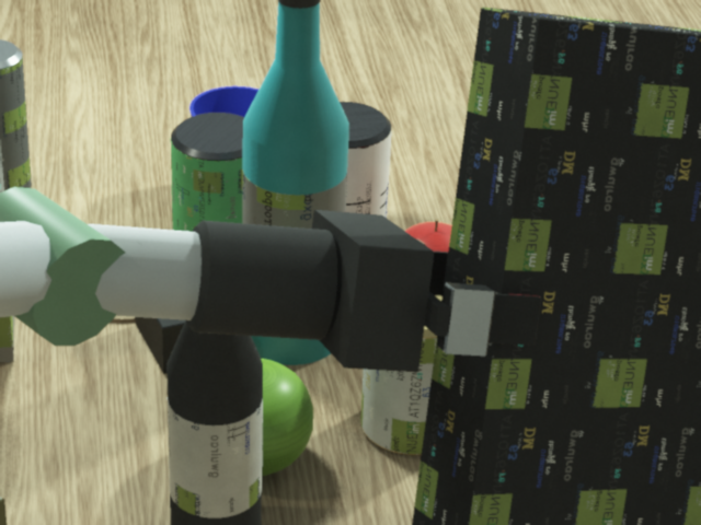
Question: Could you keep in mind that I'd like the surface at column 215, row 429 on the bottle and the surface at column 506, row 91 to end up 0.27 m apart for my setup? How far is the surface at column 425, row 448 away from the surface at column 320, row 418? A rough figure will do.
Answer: 0.4 m

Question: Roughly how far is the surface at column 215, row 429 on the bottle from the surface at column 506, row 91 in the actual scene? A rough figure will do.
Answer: 0.36 m

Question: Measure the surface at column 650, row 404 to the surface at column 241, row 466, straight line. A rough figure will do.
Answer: 0.33 m

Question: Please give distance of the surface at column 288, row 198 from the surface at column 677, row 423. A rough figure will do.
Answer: 0.44 m

